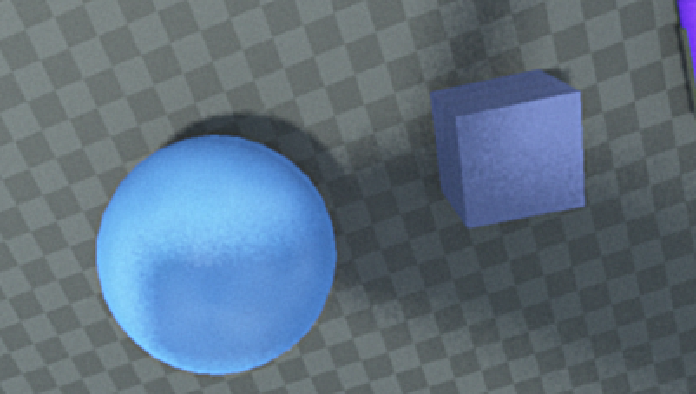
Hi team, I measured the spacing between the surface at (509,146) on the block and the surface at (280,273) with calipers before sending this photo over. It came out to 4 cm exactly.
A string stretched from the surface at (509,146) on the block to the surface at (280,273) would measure 4 cm.
